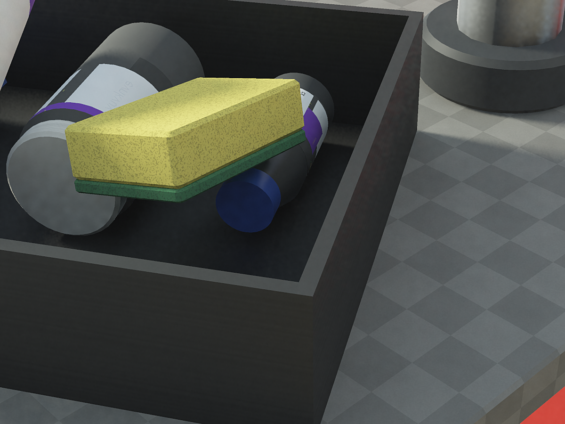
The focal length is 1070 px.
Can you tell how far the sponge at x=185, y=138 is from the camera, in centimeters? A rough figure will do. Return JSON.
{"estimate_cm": 45}
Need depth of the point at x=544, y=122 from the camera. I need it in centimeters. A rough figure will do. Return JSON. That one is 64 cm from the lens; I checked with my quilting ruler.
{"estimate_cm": 64}
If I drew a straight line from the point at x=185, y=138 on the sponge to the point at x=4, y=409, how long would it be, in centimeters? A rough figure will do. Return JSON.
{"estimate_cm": 14}
